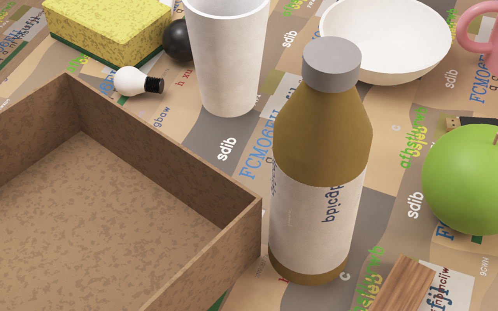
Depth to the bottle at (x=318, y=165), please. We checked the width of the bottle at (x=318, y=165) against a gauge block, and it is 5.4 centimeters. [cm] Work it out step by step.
Physical size = 5.4 cm (your figure)
Opposite edges: (272, 151), (365, 170)
Size in pixels = sqrt((365 - 272)^2 + (170 - 151)^2) = 95 px
Focal length ≈ 650 px
Distance = focal length * physical size / size in pixels = 650 * 5.4 / 95 = 36.9 cm
